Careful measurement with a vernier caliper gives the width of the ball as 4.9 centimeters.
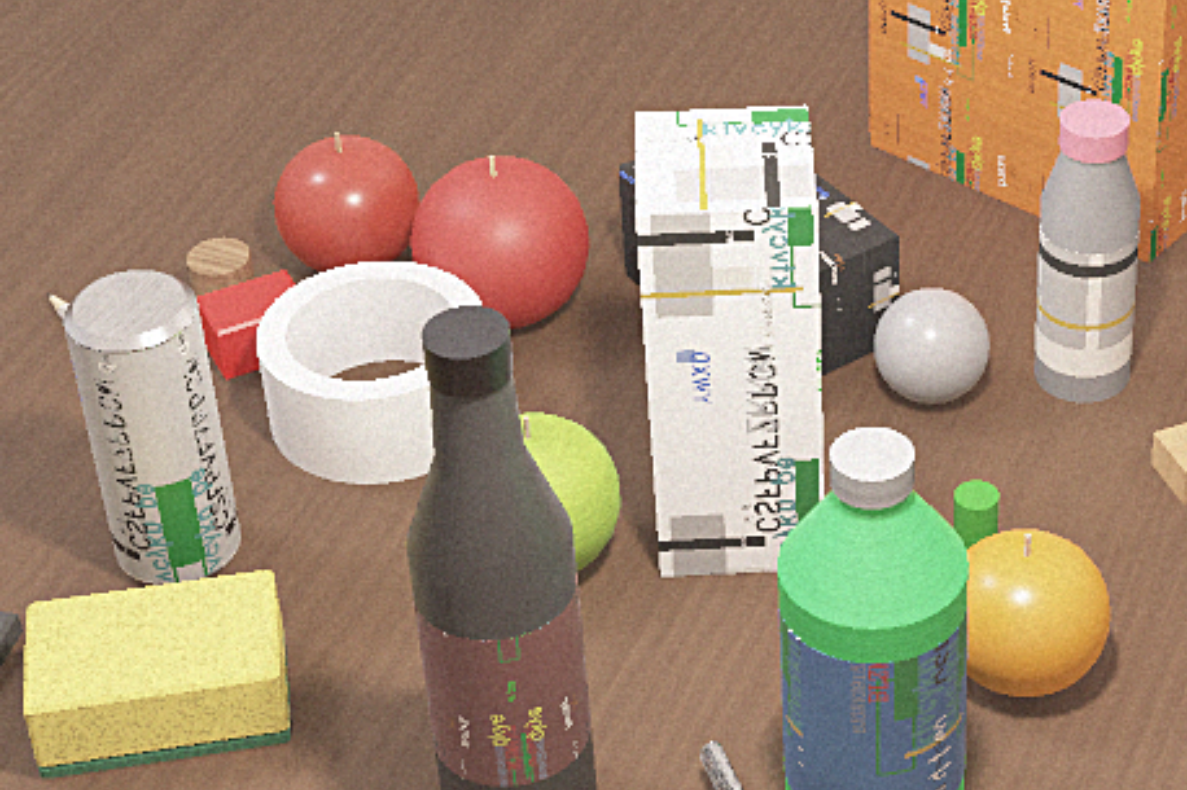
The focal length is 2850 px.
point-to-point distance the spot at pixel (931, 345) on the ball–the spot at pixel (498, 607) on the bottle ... 32.1 centimeters
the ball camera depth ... 127.5 centimeters
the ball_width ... 4.9 centimeters
